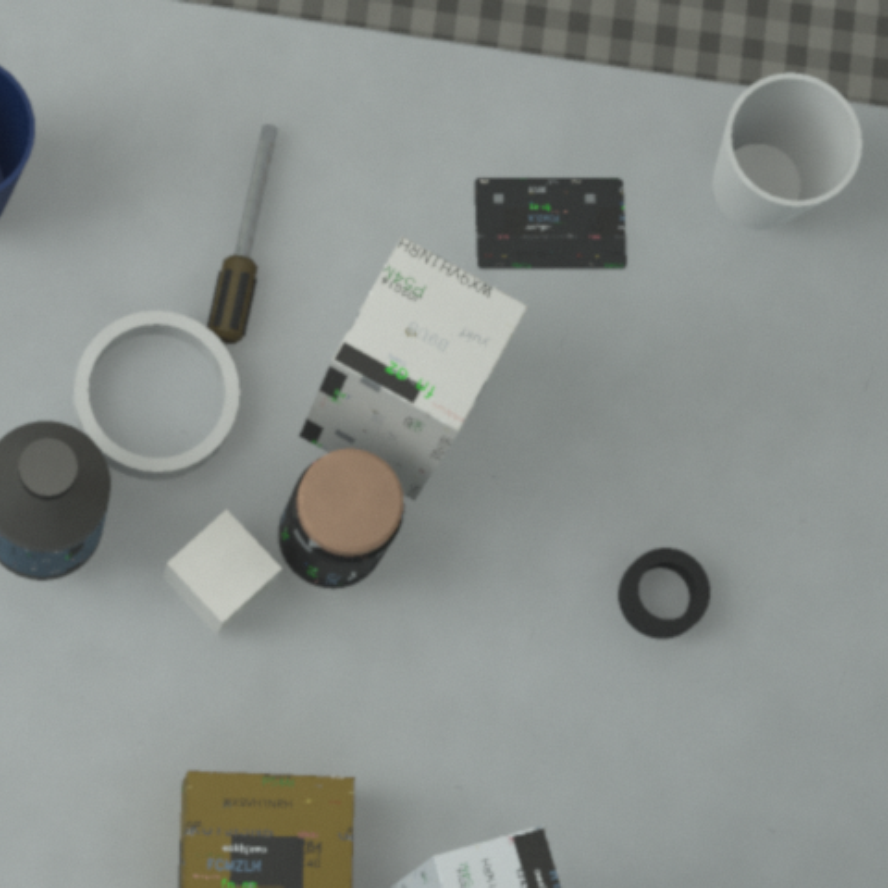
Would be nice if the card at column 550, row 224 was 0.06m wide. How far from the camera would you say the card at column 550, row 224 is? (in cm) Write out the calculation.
True span ≈ 5.3 cm
Endpoints: (550, 178), (550, 269)
Span in the image = 269 - 178 = 91 px
Focal length ≈ 3520 px
Distance from the camera = focal length * true span / span in the image = 3520 * 5.3 / 91 = 205.0 cm
